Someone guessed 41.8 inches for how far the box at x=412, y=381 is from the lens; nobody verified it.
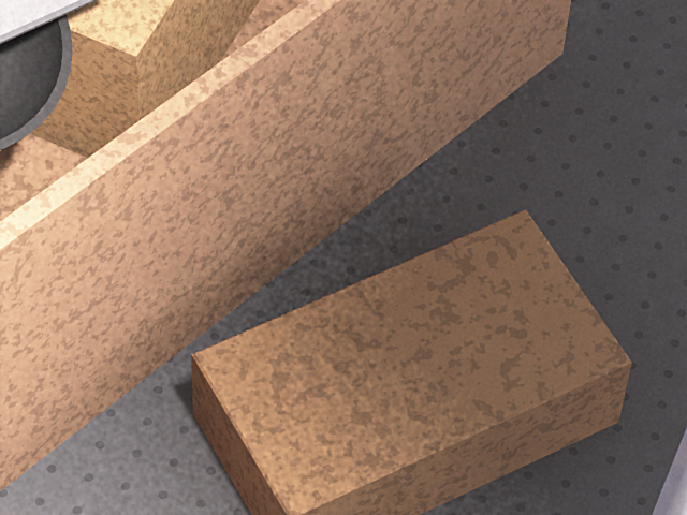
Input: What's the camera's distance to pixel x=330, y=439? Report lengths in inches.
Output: About 31.3 inches
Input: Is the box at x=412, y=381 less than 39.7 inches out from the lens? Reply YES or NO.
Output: YES
